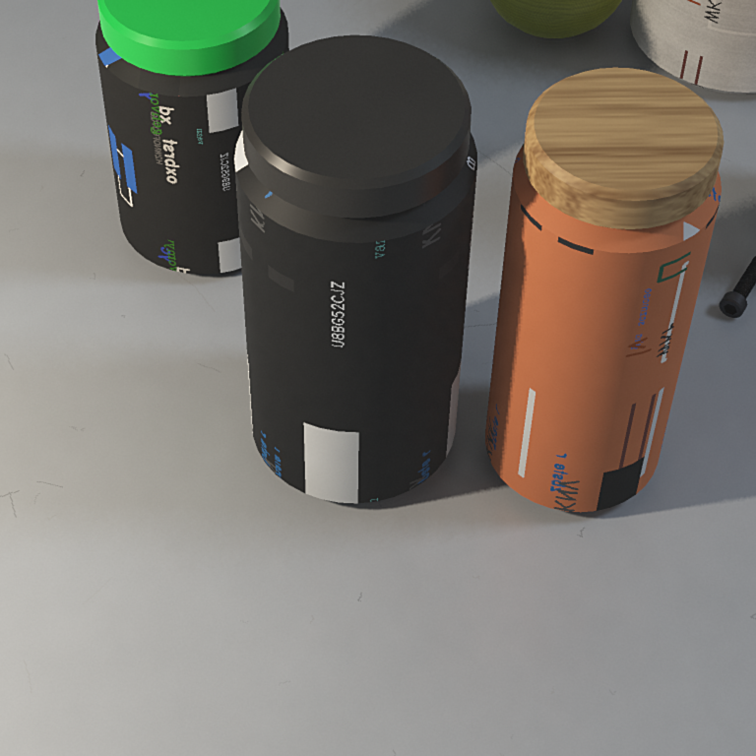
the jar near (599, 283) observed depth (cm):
49
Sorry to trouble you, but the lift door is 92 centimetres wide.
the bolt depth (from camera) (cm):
63
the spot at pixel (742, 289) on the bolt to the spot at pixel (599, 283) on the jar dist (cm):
17
